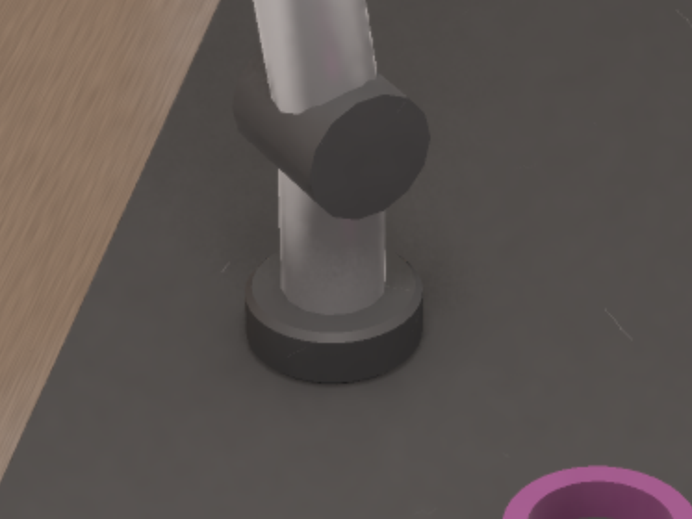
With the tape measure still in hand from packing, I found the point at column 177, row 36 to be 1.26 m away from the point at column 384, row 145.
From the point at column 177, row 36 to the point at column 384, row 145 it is 1.26 m.
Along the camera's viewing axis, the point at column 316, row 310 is 1.51 m out.
